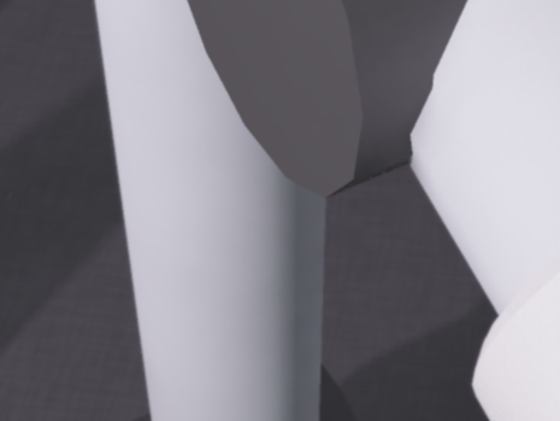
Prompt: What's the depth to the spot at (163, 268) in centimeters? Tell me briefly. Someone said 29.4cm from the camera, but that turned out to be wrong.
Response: It's roughly 38.8cm from the lens.

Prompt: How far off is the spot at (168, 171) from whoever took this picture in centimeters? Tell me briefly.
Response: That's 35.5cm.

